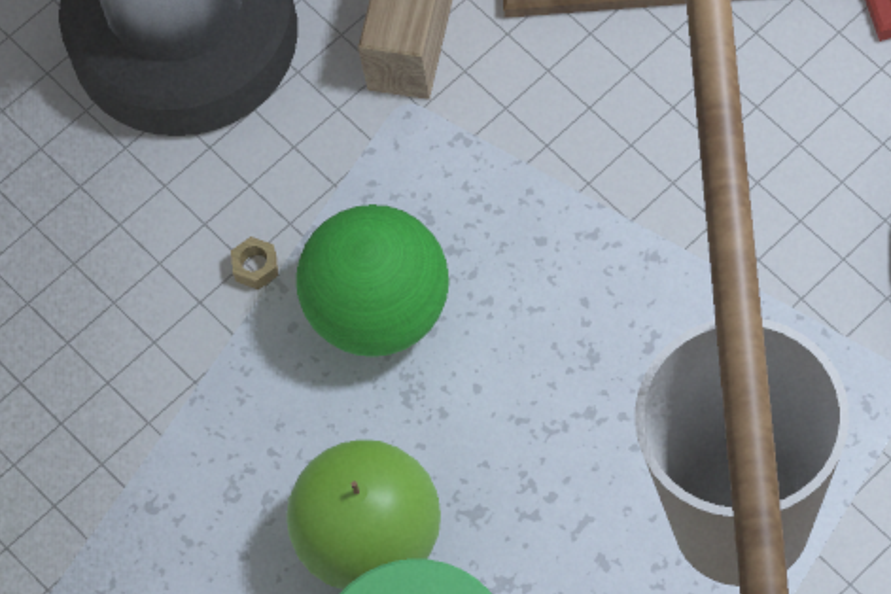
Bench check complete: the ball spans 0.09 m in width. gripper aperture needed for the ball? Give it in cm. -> 9cm.
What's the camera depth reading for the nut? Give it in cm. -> About 210.2cm.
